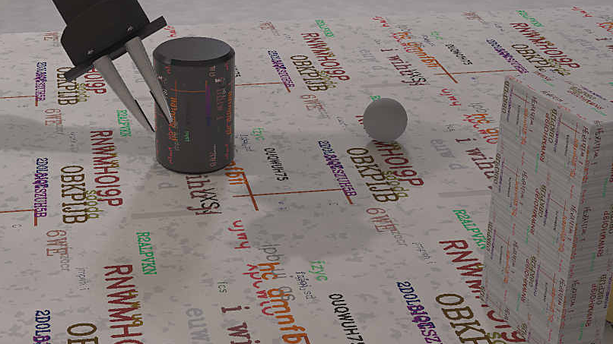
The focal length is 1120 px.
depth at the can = 99 cm.
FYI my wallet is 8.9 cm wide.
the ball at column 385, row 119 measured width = 4 cm.
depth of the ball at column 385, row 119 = 106 cm.
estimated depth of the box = 73 cm.
